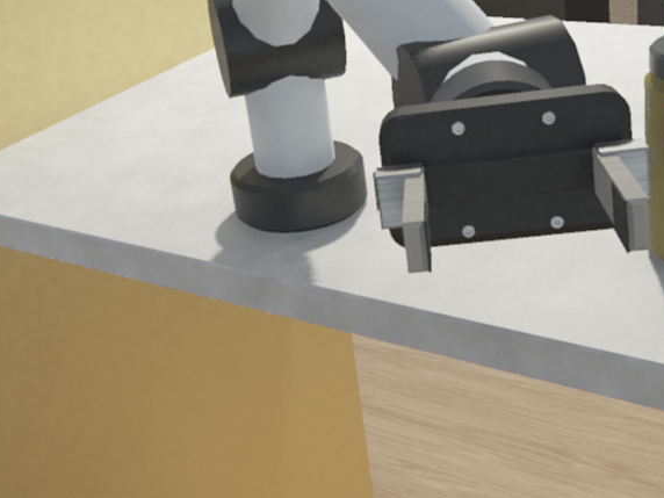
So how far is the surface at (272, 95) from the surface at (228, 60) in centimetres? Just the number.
4.4

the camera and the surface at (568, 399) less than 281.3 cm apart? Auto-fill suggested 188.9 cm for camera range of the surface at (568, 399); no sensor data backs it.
Yep.

